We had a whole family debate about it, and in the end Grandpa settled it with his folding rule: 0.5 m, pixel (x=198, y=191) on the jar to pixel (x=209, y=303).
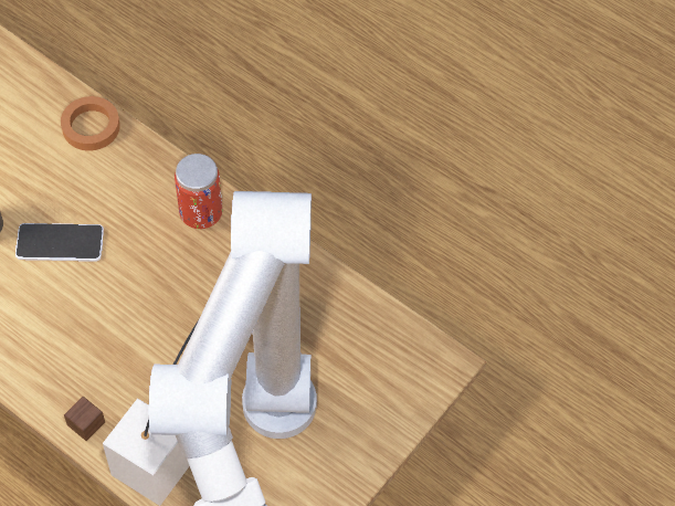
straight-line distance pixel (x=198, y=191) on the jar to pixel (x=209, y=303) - 0.5 m.
